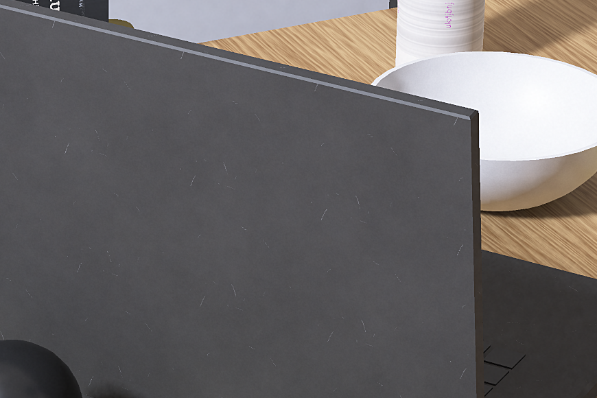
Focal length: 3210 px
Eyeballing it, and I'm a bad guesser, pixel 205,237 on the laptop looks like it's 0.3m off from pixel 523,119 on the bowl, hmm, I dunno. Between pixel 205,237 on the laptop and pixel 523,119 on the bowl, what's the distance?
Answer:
about 0.42m
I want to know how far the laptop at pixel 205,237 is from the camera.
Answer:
about 1.46m
